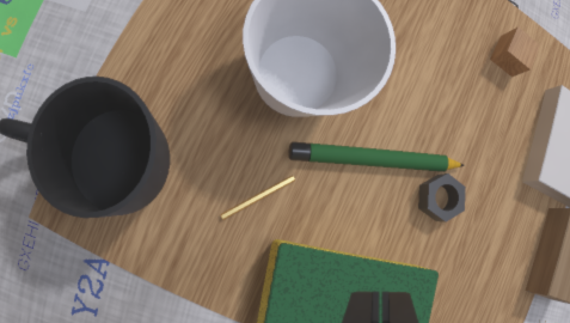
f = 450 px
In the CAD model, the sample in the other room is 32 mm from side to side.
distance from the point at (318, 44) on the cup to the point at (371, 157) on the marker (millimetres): 93
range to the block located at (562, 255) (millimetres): 319
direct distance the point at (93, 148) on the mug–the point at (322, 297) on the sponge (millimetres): 184
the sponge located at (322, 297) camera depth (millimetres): 279
